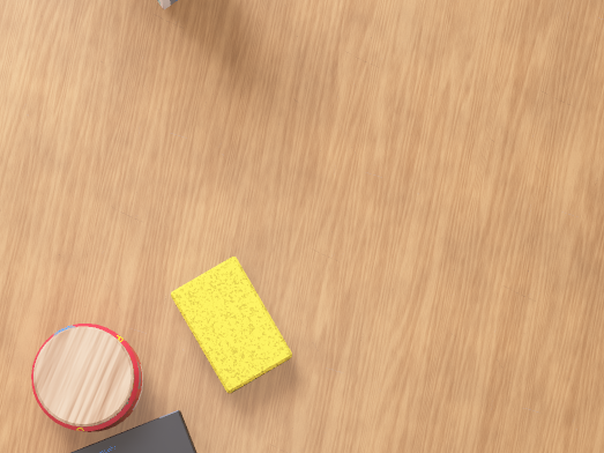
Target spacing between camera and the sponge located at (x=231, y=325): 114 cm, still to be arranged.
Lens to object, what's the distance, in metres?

1.84 m

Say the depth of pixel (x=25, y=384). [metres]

1.86 m

